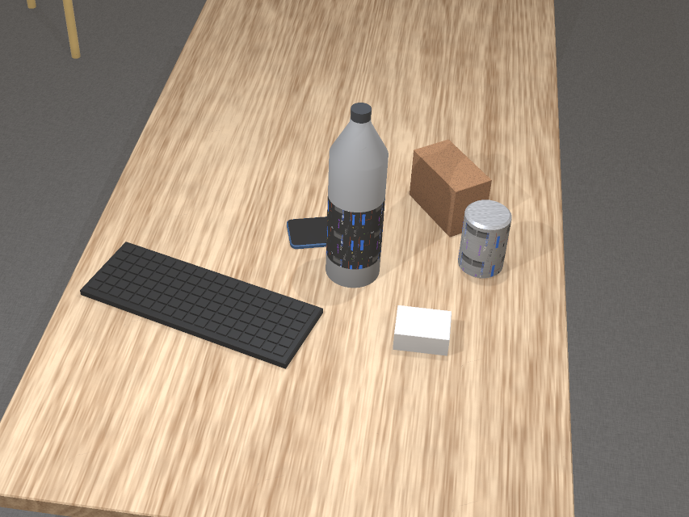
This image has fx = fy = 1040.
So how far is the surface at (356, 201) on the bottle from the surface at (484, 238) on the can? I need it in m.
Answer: 0.22 m
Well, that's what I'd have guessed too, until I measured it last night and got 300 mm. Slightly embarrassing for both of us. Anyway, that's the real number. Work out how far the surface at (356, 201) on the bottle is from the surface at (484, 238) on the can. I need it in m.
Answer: 0.3 m
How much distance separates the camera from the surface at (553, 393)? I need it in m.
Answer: 2.02 m
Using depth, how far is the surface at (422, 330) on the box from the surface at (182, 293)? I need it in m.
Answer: 0.51 m
